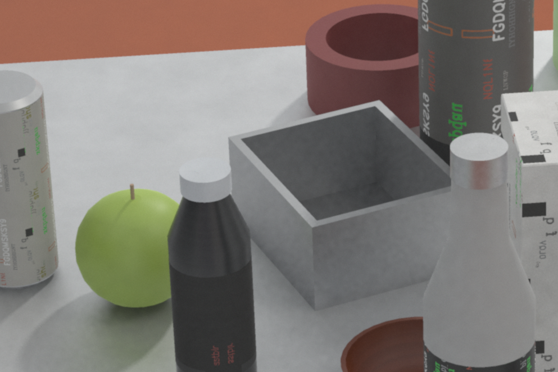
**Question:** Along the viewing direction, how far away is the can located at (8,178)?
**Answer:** 1.71 metres

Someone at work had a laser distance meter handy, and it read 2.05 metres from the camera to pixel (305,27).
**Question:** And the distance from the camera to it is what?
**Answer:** 2.05 metres

